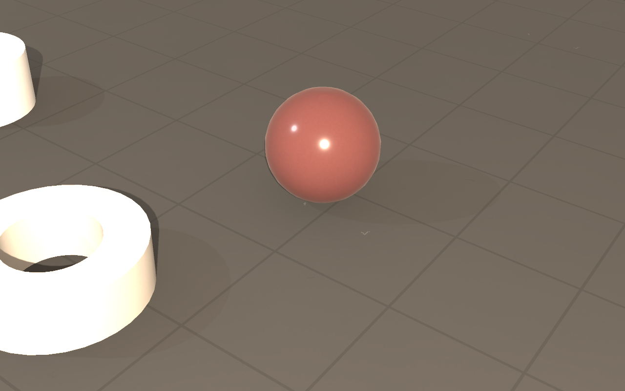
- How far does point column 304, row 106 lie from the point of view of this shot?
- 10.7 in
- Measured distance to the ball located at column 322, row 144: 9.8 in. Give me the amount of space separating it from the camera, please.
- 9.8 in
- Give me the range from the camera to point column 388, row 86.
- 13.9 in
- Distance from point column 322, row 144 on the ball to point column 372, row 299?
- 2 in
